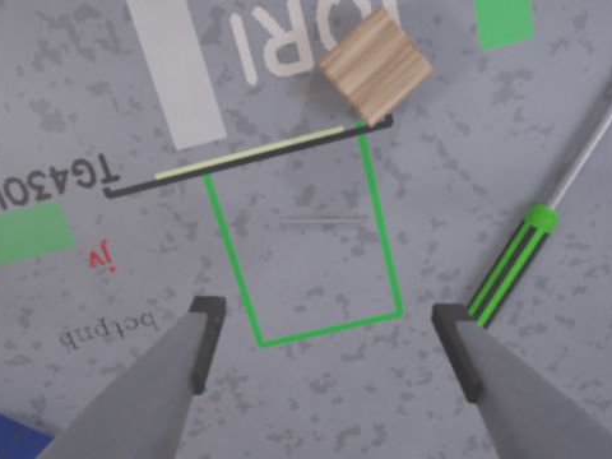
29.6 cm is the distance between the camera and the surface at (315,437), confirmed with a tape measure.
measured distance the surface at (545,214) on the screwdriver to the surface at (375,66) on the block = 10.8 cm.
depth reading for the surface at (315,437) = 29.6 cm.
